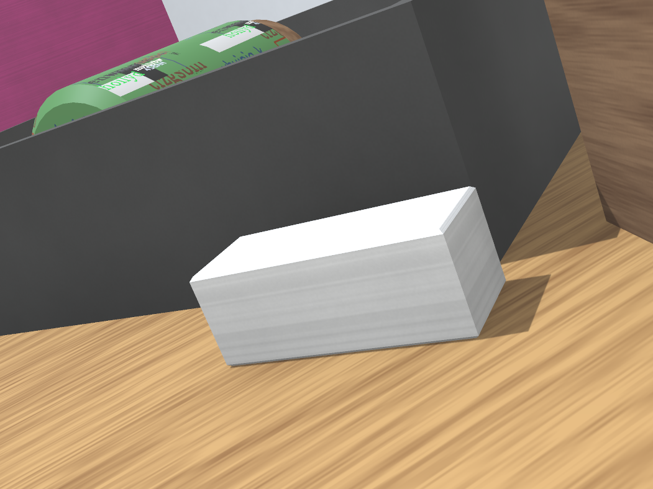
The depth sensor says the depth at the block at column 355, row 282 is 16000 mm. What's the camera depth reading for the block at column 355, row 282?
That 16000 mm doesn't fit this picture. I'd estimate 196 mm.

